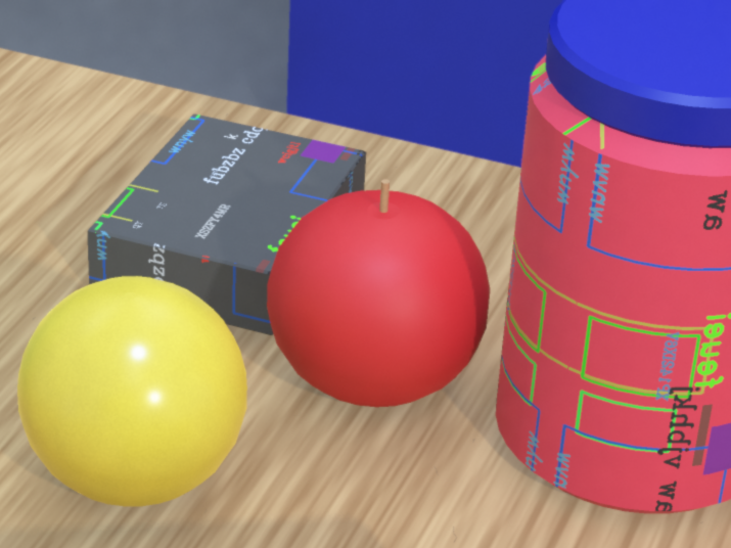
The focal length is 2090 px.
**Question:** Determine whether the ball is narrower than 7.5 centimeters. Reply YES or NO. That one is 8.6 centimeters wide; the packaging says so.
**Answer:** NO

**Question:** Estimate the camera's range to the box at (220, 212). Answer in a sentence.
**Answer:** It's 92.9 centimeters away.

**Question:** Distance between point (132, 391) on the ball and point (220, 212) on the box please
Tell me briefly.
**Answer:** Straight line: 19.2 centimeters.

